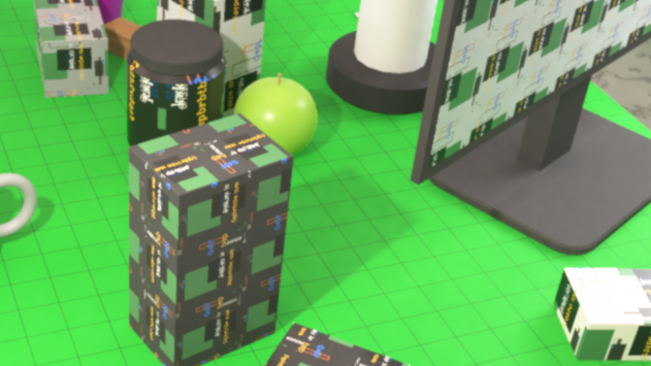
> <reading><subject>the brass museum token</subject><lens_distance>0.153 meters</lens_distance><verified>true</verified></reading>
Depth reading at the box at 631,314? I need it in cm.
about 82 centimetres
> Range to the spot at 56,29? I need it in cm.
about 104.2 centimetres
